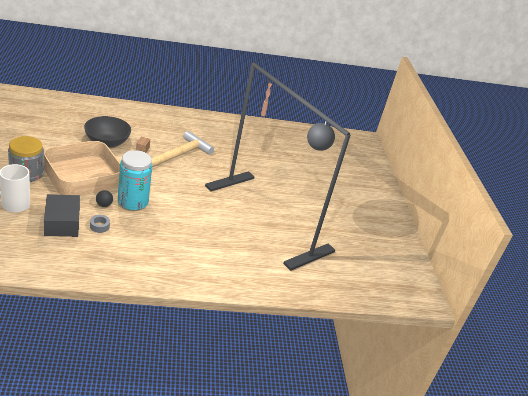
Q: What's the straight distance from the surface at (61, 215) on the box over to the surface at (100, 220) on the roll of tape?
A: 11 centimetres
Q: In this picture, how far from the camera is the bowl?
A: 197 centimetres
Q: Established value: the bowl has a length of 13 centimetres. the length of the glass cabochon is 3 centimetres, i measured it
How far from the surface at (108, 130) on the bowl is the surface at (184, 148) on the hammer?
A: 24 centimetres
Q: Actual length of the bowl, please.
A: 13 centimetres
